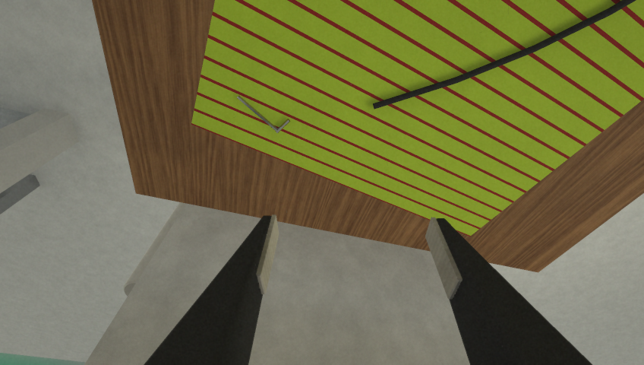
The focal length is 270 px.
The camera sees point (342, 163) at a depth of 31.3 cm.
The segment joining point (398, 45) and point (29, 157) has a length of 156.8 cm.
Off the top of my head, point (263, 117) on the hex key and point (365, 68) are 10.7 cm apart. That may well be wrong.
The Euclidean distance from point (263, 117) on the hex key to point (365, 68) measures 11.3 cm.
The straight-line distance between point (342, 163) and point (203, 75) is 17 cm.
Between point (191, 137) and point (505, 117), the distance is 33.6 cm.
